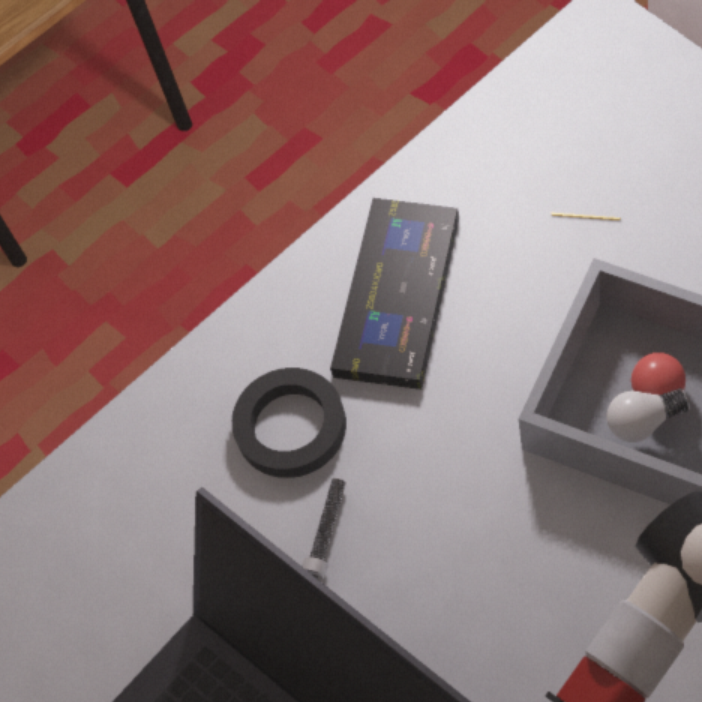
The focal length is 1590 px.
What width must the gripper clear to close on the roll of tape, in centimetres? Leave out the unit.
11

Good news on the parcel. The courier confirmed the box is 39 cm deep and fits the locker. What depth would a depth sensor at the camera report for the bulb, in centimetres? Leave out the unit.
158

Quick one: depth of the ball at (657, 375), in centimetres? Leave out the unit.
162

